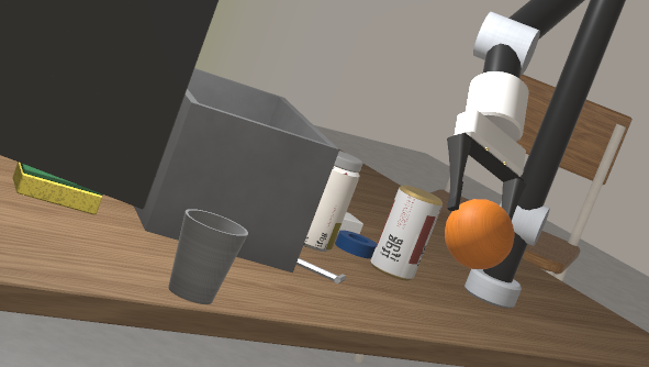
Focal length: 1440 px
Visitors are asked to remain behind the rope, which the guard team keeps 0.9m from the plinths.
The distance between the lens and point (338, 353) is 3.9m.
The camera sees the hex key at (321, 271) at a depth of 1.9m.
